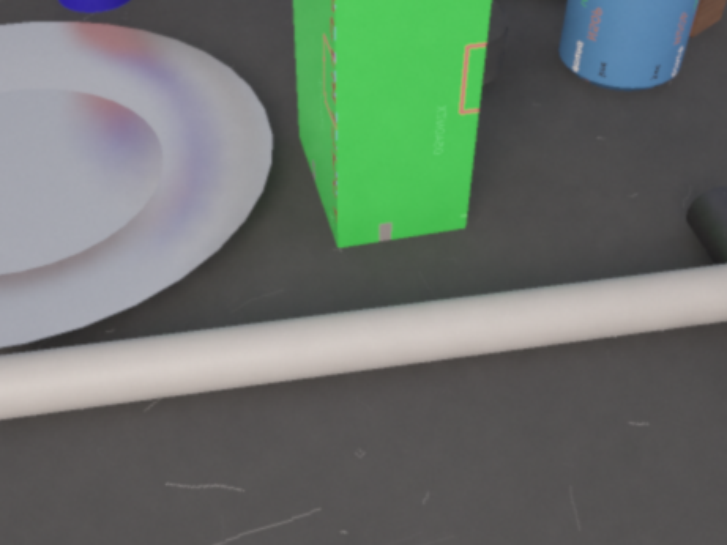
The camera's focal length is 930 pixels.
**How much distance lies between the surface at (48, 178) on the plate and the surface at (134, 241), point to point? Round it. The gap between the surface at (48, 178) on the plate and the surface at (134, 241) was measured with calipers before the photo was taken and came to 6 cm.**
6 cm

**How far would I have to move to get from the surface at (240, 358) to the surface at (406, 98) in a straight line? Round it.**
10 cm

